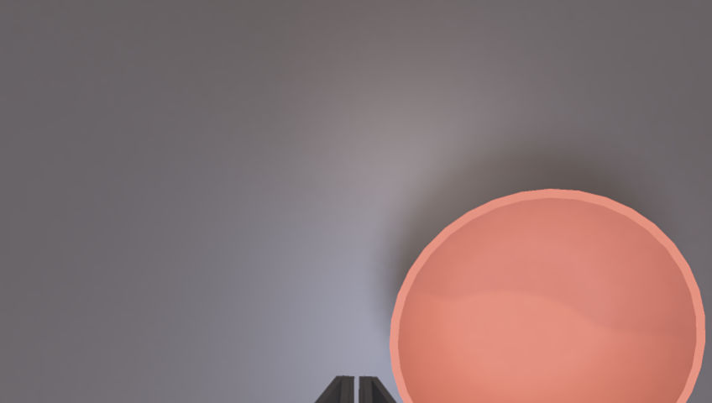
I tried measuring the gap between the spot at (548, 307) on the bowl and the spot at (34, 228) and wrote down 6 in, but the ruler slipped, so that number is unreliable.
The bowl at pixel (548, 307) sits 8 in from the camera.
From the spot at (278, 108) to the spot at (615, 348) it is 7 in.
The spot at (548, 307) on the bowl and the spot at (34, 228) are 9 in apart.
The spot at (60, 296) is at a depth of 8 in.
